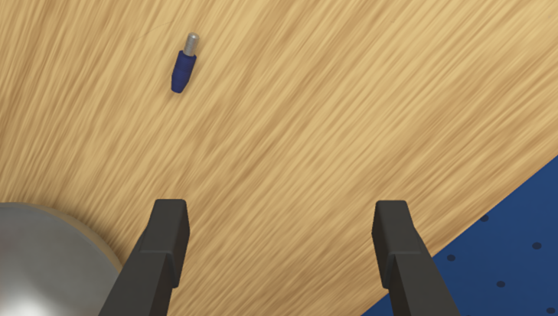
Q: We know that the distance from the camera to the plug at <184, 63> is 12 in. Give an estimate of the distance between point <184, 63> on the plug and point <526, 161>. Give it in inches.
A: 8.2 in
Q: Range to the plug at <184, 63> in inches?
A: 12 in
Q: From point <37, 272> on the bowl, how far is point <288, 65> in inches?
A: 11.8 in
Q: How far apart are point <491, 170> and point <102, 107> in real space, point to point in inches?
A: 10.1 in
